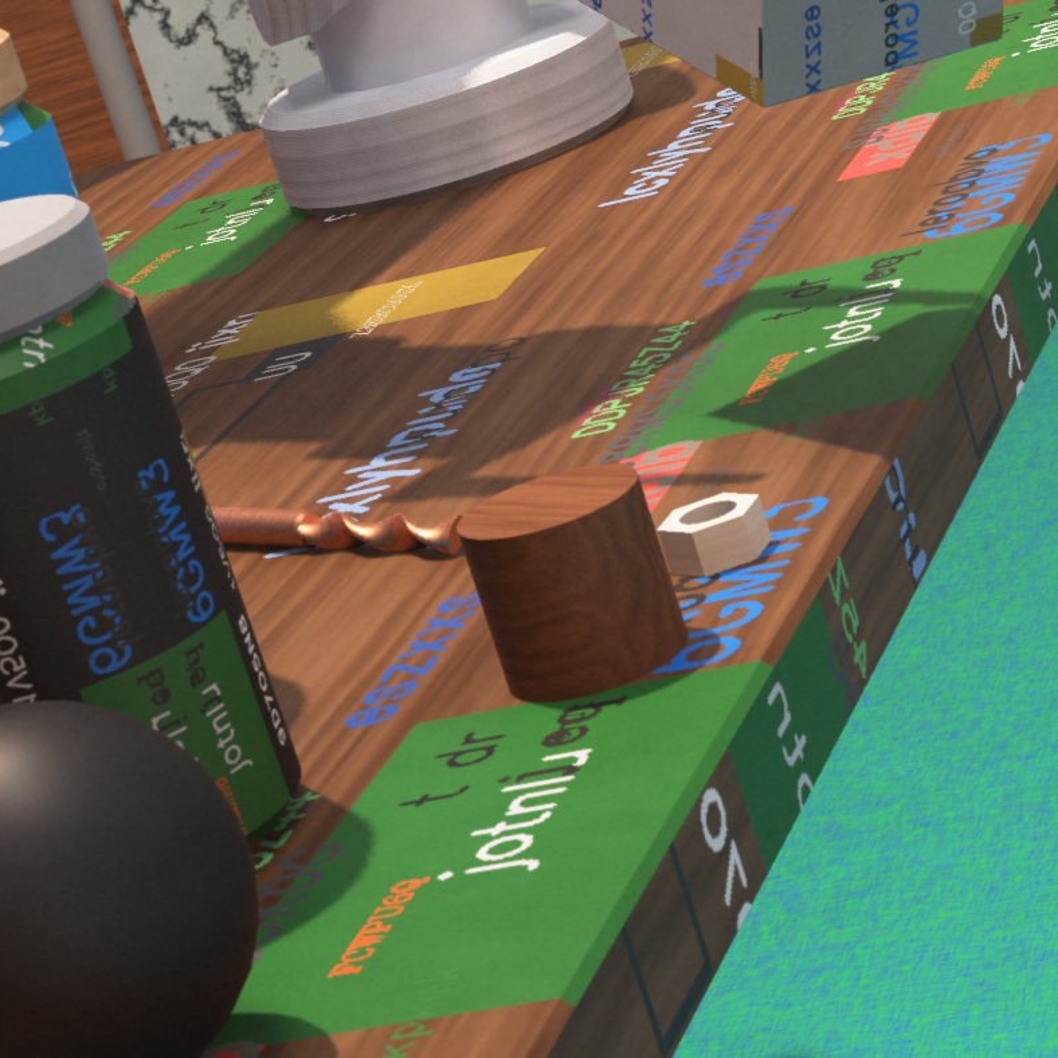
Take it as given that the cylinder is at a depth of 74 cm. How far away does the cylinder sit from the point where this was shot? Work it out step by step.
Depth = 74.0 cm (as stated)
Answer: 74.0 cm
